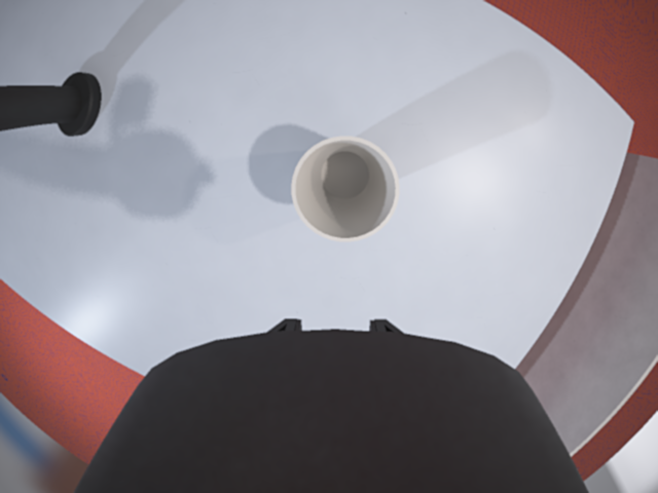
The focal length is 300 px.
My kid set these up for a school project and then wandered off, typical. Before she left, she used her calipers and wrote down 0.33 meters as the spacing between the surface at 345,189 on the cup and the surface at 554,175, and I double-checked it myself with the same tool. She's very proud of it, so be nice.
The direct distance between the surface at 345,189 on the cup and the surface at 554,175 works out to 0.33 meters.
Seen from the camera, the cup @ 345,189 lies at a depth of 0.38 meters.
